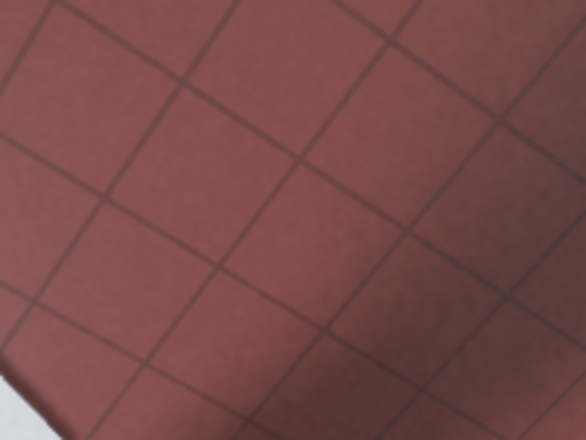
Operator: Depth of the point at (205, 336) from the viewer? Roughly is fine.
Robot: 10 cm
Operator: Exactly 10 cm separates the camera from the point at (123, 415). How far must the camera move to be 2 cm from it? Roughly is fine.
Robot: 8 cm
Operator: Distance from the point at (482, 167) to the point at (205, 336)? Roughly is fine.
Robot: 3 cm
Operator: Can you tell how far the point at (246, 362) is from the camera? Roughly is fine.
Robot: 10 cm
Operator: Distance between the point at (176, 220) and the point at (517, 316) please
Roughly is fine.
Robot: 4 cm
